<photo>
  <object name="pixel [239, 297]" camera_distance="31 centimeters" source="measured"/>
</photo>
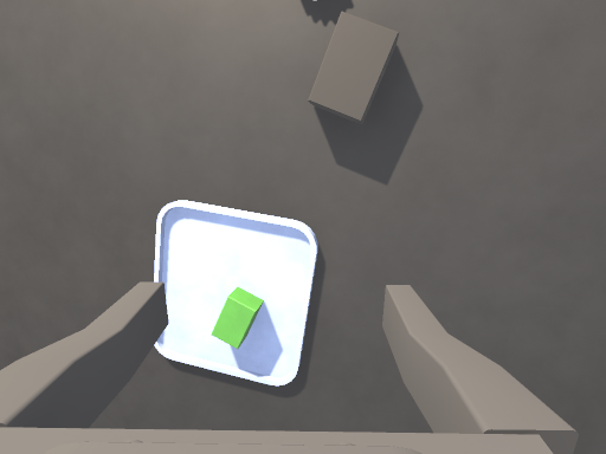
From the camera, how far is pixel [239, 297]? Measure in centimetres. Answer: 31
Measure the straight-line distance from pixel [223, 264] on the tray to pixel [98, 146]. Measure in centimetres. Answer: 16.1
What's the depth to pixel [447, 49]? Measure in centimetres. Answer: 25.7
